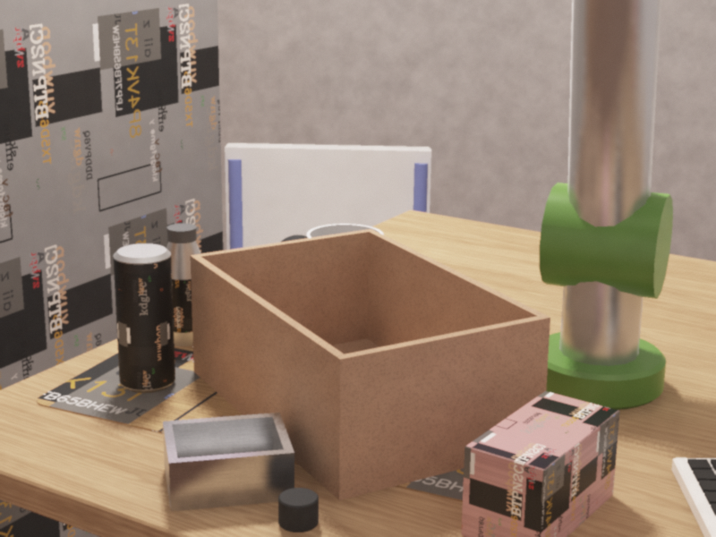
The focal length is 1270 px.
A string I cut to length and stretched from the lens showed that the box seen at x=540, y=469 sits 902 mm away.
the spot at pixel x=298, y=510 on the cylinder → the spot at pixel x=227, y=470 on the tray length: 69 mm
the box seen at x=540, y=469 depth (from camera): 902 mm
